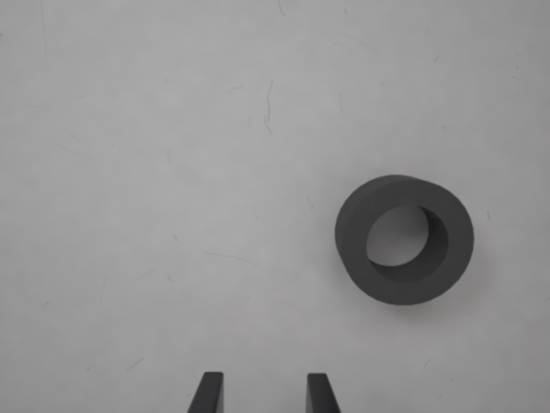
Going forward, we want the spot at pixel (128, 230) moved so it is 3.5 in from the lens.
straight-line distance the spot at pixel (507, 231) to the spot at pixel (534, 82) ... 2.5 in
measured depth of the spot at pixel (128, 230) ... 6.2 in
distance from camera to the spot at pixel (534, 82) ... 5.5 in
